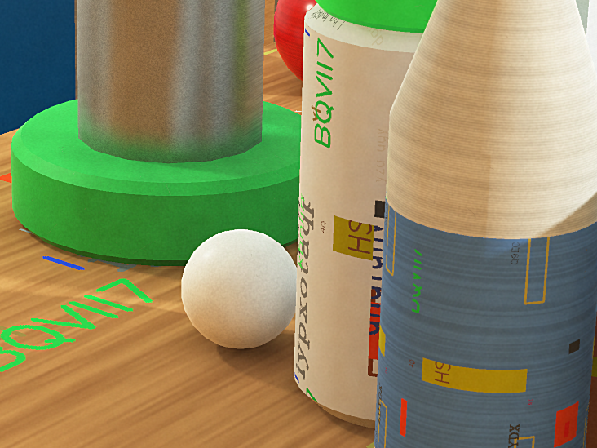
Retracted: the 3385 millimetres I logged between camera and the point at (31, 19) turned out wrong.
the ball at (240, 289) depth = 728 millimetres
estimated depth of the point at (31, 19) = 2566 millimetres
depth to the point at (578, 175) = 542 millimetres
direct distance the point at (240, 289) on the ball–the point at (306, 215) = 54 millimetres
